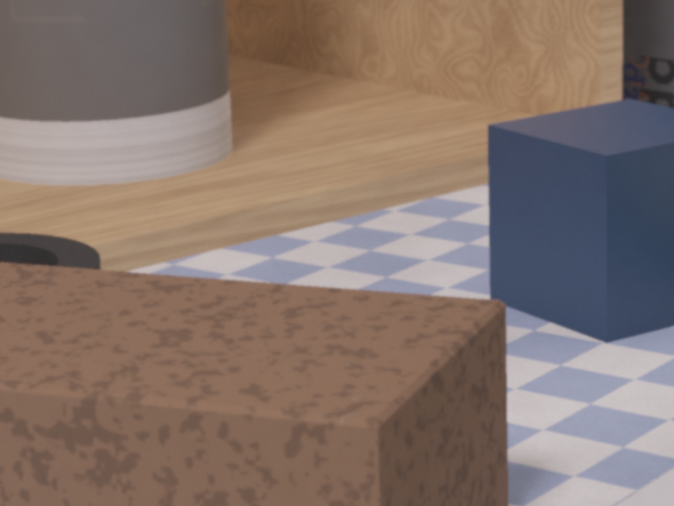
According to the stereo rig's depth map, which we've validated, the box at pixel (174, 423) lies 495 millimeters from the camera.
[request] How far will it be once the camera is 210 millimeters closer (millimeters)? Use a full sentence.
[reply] It works out to 285 millimeters.
